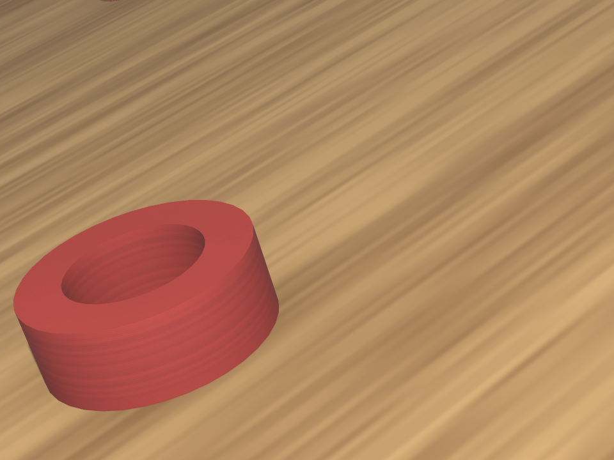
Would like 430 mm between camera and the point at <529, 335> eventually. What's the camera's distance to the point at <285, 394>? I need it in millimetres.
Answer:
292 mm
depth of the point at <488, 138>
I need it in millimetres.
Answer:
368 mm
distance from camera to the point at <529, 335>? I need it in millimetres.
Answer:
286 mm
